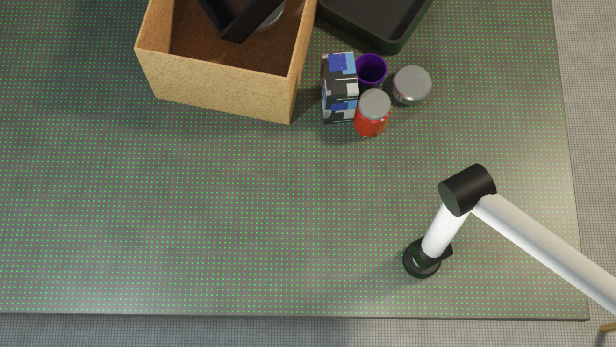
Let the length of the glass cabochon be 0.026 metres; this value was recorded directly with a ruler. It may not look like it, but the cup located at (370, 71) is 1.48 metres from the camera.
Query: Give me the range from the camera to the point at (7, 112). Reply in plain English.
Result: The point at (7, 112) sits 1.47 metres from the camera.
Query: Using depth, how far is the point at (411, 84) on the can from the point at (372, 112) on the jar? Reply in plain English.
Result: The straight-line distance between the point at (411, 84) on the can and the point at (372, 112) on the jar is 0.16 metres.
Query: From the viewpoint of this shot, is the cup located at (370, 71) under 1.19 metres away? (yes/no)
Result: no
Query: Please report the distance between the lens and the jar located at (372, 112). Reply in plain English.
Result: The jar located at (372, 112) sits 1.37 metres from the camera.
